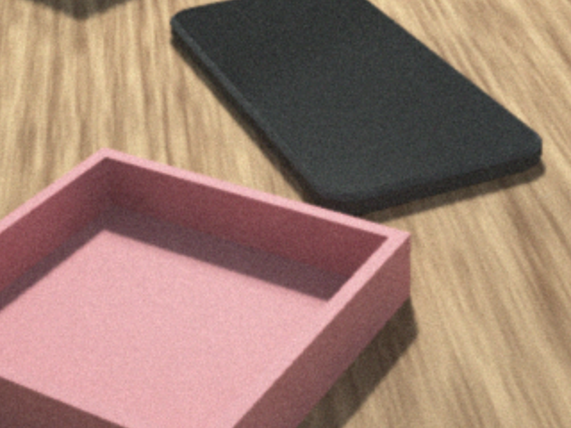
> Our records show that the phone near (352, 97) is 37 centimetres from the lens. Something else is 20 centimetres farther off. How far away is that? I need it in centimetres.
57 centimetres.
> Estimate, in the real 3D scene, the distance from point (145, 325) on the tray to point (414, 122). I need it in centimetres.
About 10.8 centimetres.
